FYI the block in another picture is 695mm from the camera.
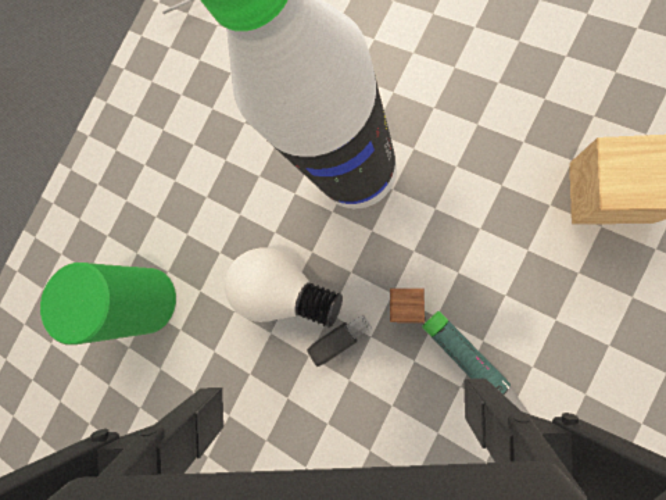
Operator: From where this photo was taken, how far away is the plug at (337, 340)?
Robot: 259mm
